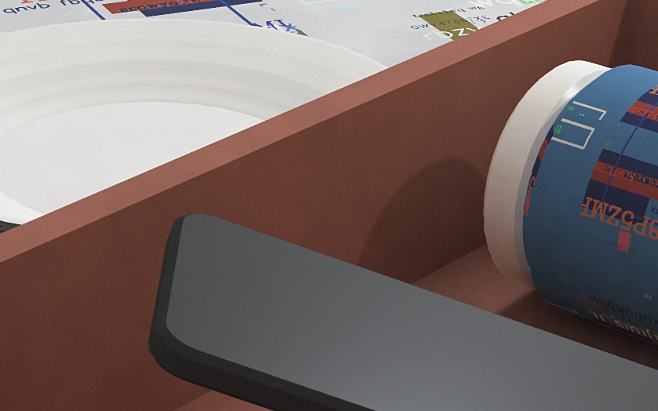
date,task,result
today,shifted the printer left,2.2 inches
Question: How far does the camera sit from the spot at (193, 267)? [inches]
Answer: Roughly 22.7 inches from the viewpoint.

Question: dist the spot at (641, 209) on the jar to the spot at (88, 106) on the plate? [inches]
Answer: Roughly 11 inches.

